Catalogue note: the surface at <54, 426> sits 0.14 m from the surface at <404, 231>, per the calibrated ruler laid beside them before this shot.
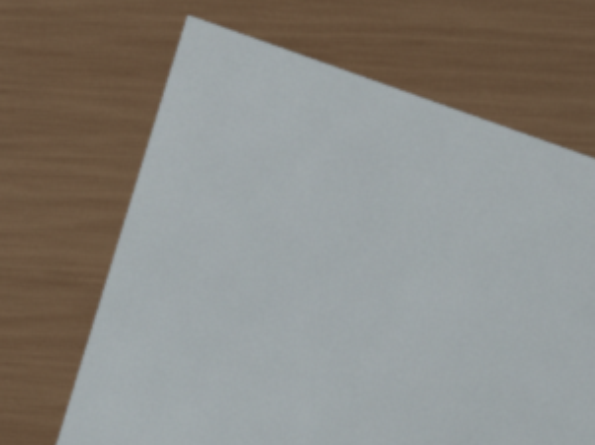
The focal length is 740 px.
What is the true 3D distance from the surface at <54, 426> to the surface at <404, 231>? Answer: 0.14 m
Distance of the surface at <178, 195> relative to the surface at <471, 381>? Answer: ~0.115 m
